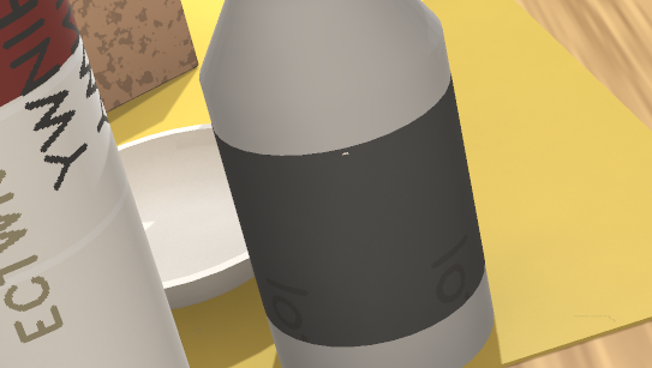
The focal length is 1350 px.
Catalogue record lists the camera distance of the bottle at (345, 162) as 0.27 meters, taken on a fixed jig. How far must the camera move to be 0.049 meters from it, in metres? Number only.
0.221
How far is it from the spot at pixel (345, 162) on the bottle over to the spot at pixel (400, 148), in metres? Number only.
0.012
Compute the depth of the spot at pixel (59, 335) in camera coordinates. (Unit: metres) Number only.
0.231
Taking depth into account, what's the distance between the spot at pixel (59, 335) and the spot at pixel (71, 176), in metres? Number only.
0.028
